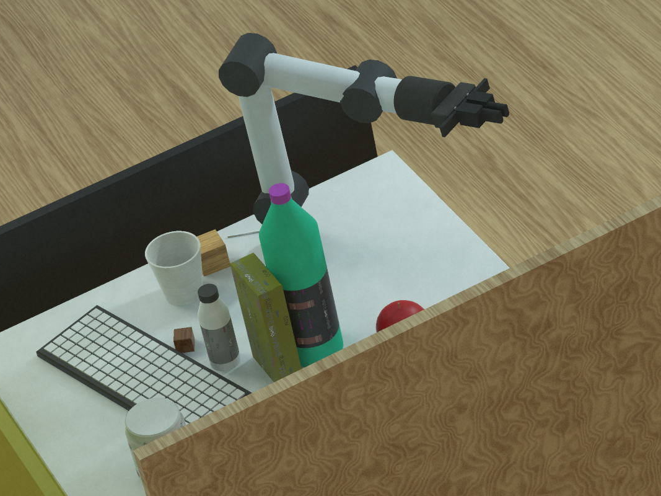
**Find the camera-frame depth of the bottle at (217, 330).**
I'd estimate 4.01m.

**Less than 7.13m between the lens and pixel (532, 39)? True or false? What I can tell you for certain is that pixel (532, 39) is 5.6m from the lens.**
True

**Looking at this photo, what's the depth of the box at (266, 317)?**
3.89m.

